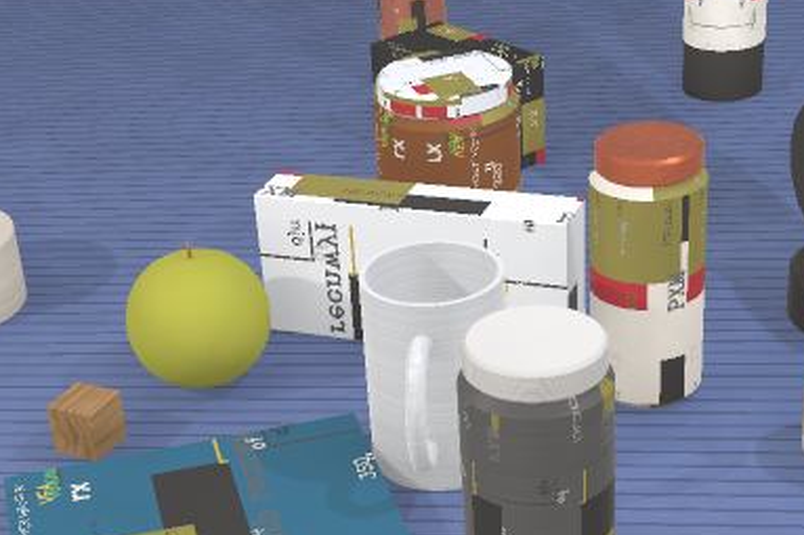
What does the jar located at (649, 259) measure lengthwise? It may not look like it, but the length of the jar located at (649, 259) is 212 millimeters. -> From what you told me, 212 millimeters.
